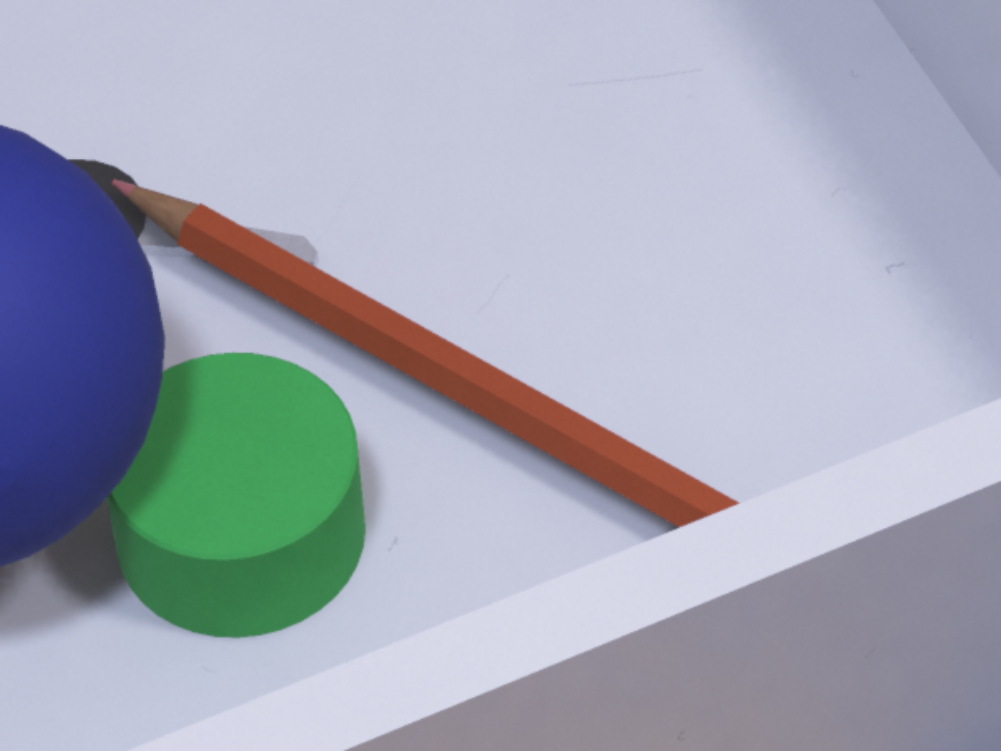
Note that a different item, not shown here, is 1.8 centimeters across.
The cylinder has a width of 3.8 centimeters.
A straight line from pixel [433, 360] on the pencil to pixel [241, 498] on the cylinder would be 4.6 centimeters long.
